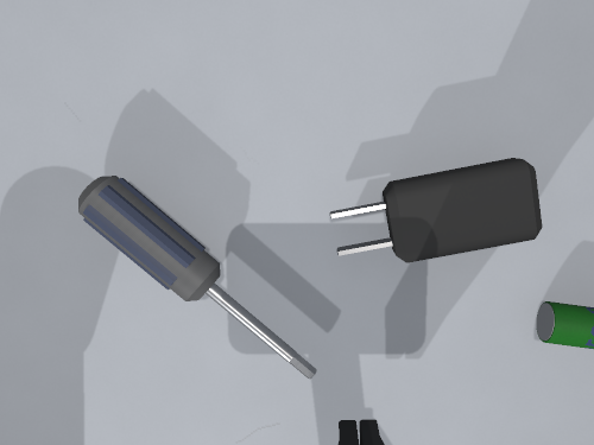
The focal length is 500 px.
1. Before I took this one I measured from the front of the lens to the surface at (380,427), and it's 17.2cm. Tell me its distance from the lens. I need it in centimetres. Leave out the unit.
17.2
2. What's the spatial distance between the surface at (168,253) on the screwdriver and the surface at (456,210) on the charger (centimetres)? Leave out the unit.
8.5
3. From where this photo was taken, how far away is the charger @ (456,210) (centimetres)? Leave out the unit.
14.1
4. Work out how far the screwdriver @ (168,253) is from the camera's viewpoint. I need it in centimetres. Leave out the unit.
15
